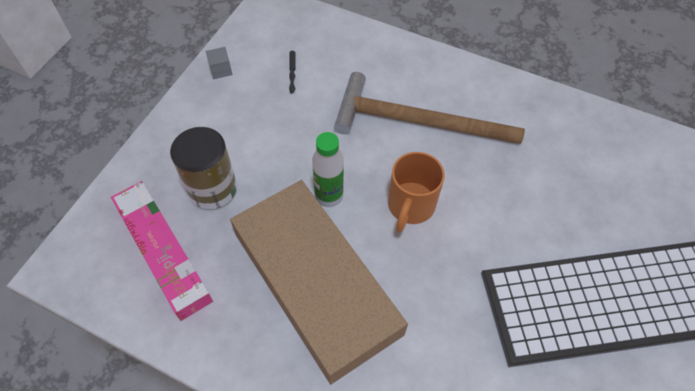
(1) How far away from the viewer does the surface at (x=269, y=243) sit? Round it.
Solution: 76 centimetres
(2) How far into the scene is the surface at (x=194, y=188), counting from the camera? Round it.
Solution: 79 centimetres
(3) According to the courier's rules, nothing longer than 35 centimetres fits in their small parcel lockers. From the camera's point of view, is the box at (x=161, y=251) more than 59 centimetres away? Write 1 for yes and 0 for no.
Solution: 1
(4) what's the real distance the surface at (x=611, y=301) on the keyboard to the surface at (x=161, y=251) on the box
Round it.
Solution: 60 centimetres
